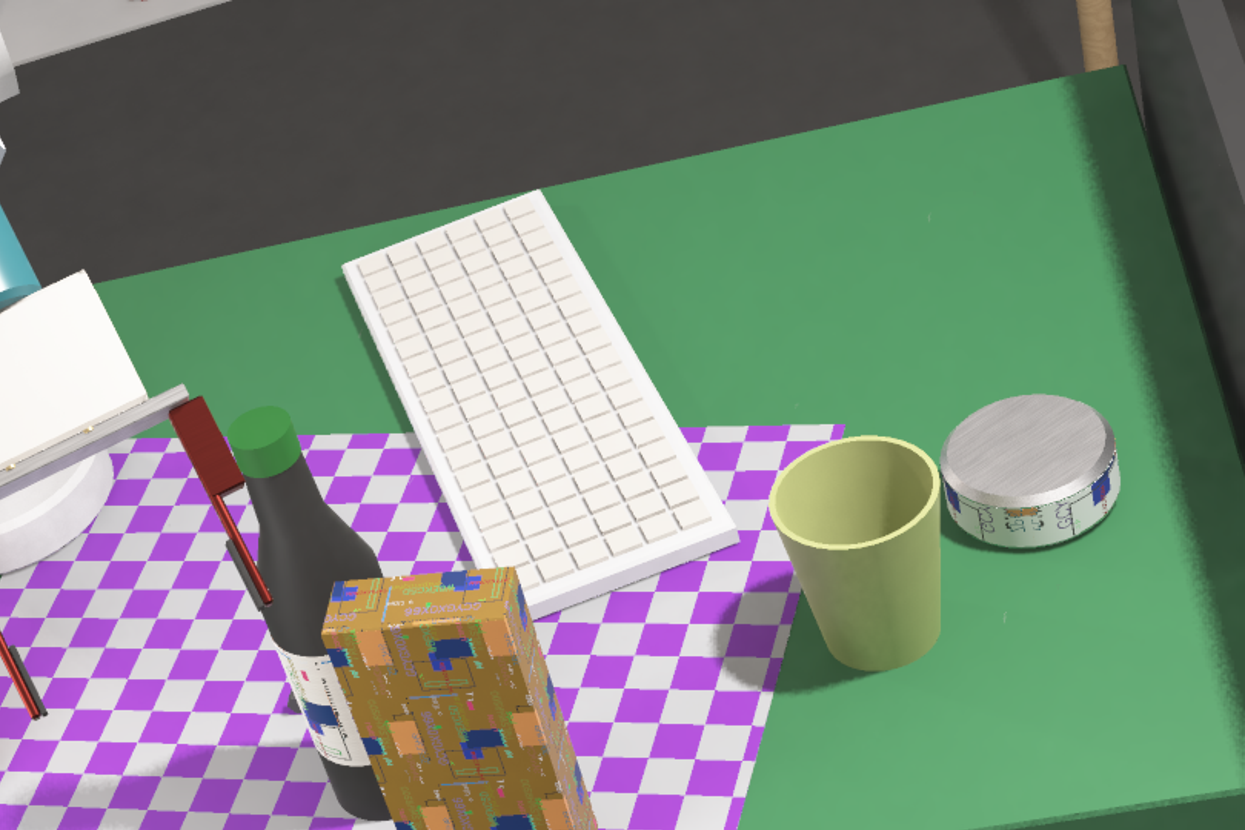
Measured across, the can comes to 8 cm.
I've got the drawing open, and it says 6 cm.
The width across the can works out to 6 cm.
